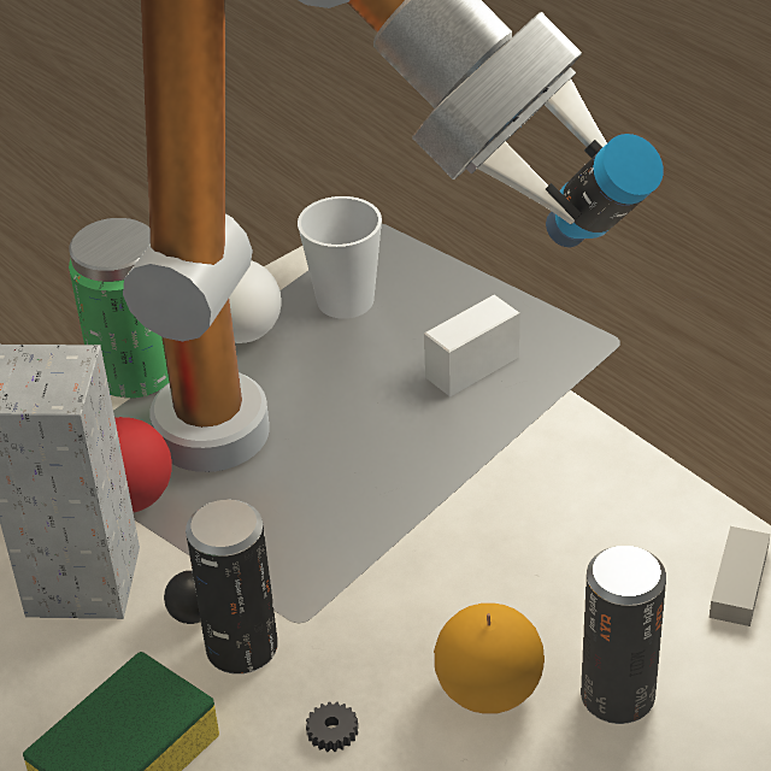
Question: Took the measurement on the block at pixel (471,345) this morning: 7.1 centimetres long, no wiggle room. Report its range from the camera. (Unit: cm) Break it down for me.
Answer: Physical span ≈ 7.1 cm, as given
Edges: (425, 371), (519, 319)
Span in the image = √((519 − 425)² + (371 − 319)²) = 107 px
Focal length ≈ 1800 px
Distance from the camera = focal length × physical span ÷ span in the image = 1800 × 7.1 ÷ 107 = 119.4 cm
